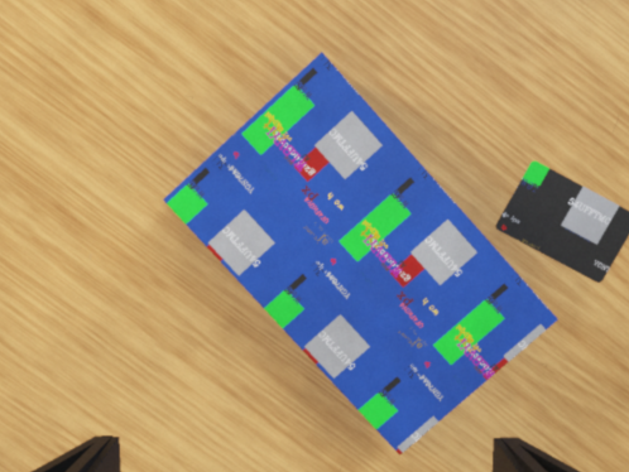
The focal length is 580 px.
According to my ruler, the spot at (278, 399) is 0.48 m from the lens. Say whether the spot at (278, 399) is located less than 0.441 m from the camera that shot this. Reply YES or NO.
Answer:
NO
